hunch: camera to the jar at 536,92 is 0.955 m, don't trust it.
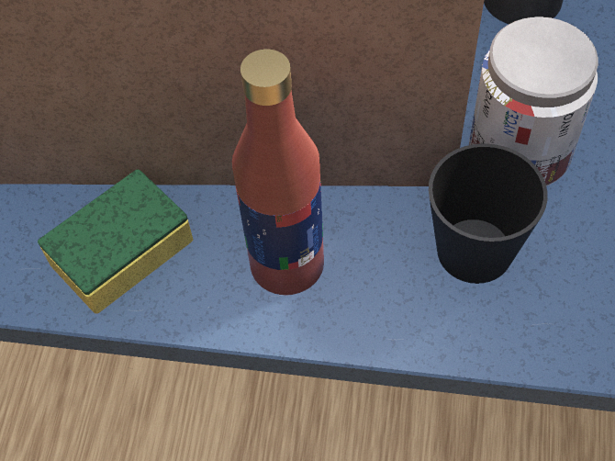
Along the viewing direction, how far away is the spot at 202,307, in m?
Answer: about 0.754 m
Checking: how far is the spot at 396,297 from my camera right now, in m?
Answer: about 0.752 m
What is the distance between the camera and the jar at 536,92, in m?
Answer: about 0.703 m
